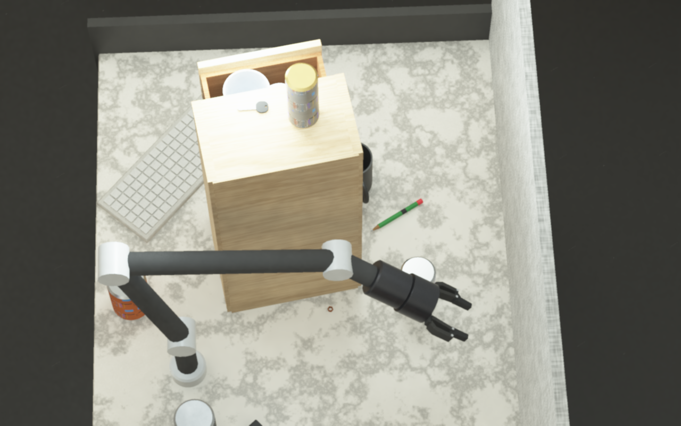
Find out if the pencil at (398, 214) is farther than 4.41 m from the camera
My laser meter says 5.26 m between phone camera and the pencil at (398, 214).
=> yes
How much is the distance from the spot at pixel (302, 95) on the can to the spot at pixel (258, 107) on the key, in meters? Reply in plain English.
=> I get 0.2 m.
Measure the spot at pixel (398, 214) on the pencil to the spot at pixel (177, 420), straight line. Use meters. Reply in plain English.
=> 0.86 m
